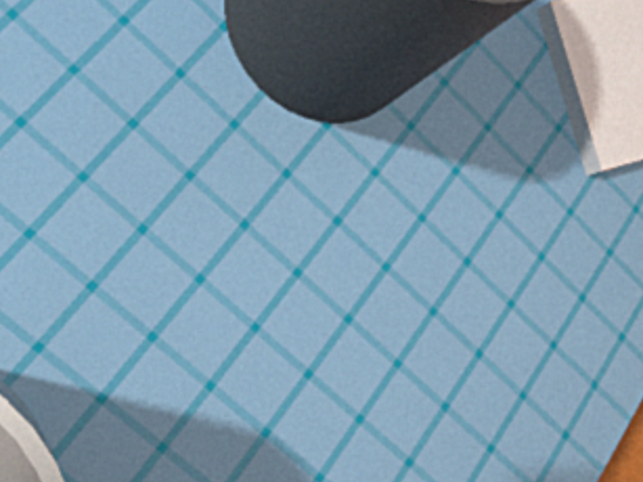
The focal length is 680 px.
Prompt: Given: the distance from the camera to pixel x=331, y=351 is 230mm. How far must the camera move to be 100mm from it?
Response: 130mm

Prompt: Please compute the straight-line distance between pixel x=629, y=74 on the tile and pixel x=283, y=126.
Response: 152mm

